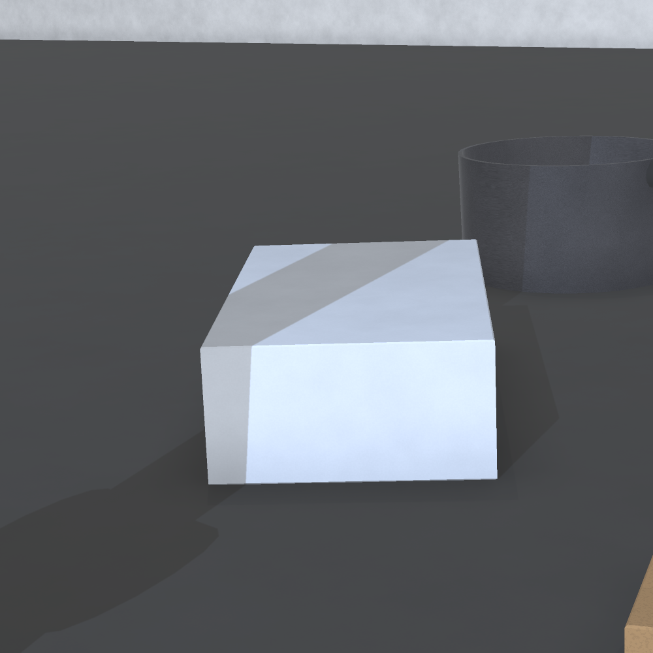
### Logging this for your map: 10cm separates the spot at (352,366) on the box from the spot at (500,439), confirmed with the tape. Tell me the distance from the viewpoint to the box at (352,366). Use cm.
67.4 cm.

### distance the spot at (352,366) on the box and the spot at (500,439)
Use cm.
10 cm.

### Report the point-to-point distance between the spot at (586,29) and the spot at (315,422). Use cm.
244.2 cm.

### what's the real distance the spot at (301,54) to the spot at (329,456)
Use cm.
252.2 cm.

